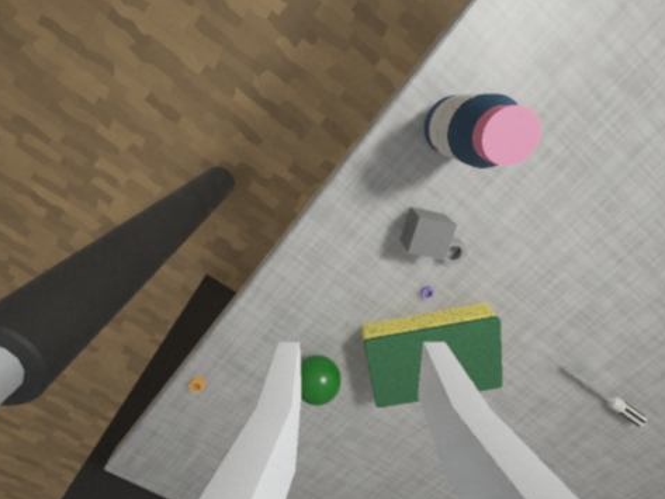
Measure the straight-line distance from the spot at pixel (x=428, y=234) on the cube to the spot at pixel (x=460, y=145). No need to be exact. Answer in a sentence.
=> I get 8 cm.
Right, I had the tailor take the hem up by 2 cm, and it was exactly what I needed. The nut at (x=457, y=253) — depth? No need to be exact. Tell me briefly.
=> Close to 31 cm.
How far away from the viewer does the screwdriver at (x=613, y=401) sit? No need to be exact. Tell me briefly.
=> 37 cm, roughly.
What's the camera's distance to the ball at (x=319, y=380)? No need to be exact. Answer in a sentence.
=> The ball at (x=319, y=380) sits about 31 cm away.
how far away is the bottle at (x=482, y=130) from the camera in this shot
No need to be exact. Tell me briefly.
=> 19 cm, roughly.
